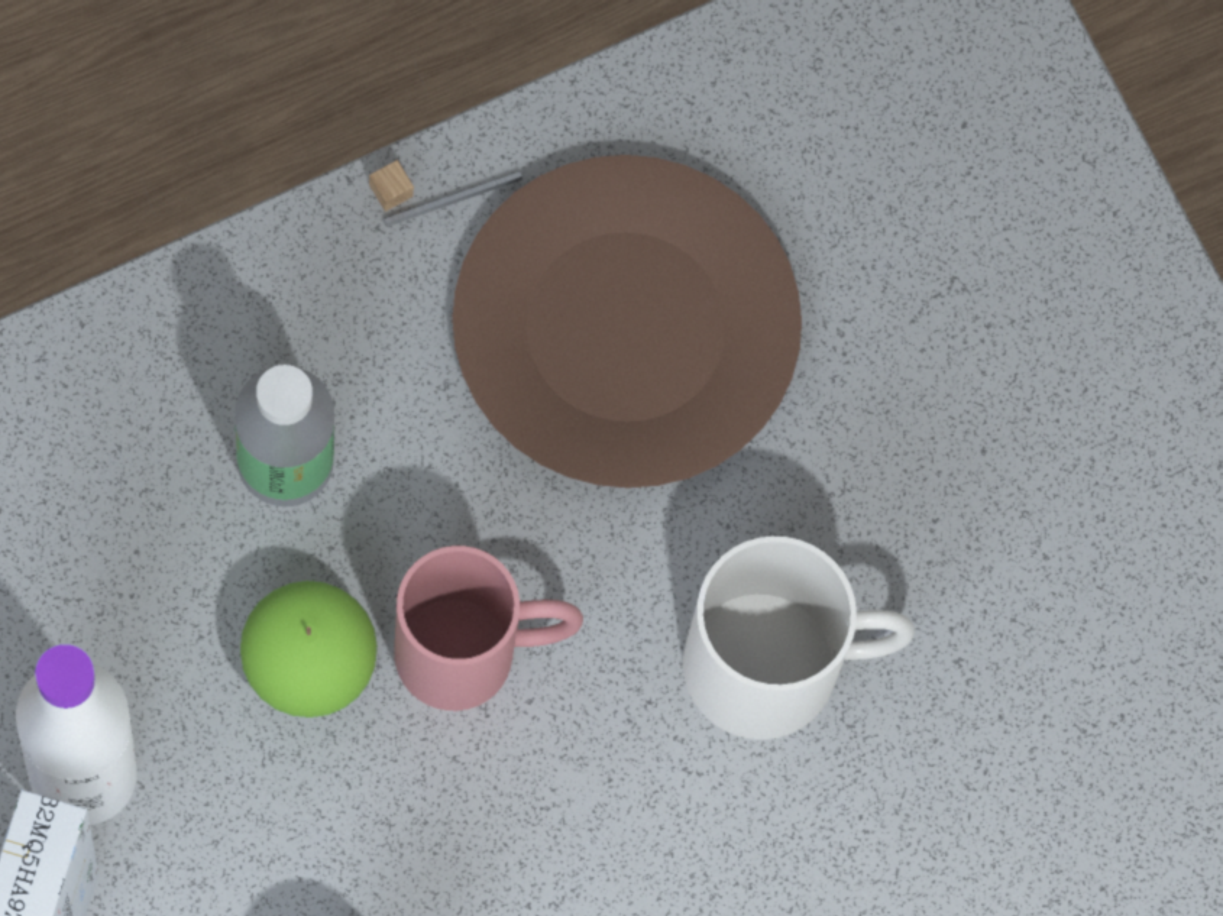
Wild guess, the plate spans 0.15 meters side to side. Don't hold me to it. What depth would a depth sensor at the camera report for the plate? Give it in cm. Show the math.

True size ≈ 19.6 cm
Edges: (453, 321), (801, 321)
Apparent size = 801 − 453 = 348 px
Focal length ≈ 5400 px
Distance from the camera = focal length × true size / apparent size = 5400 × 19.6 / 348 = 304.1 cm
